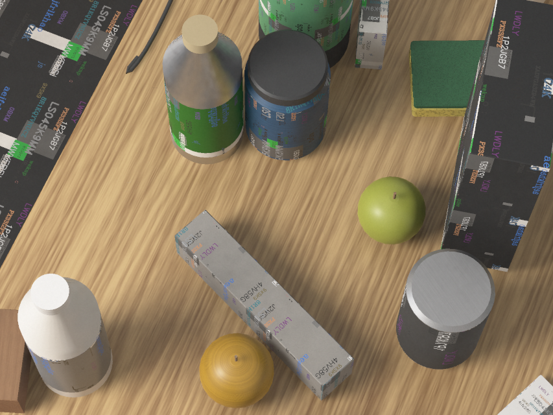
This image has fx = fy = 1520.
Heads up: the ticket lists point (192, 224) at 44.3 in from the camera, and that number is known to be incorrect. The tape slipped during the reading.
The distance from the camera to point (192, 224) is 53.2 in.
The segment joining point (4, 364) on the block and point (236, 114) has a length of 11.8 in.
